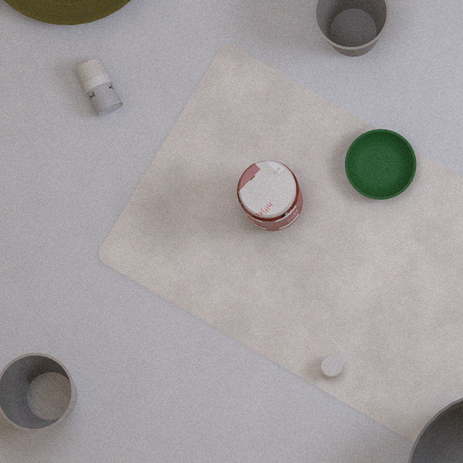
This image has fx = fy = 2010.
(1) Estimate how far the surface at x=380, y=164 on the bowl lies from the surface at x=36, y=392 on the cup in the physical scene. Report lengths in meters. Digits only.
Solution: 0.48
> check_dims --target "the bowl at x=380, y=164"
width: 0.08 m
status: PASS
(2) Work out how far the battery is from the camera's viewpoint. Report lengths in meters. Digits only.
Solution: 2.25
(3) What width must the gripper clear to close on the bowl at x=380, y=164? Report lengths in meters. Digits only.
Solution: 0.08
